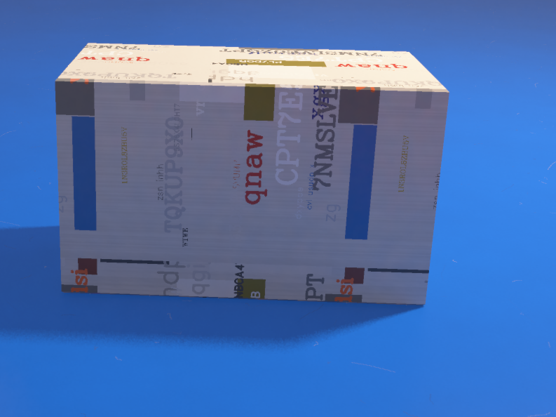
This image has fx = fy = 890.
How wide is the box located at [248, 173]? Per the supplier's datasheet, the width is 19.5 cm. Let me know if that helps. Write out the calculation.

Real span ~ 19.5 cm (your figure)
Answer: 19.5 cm
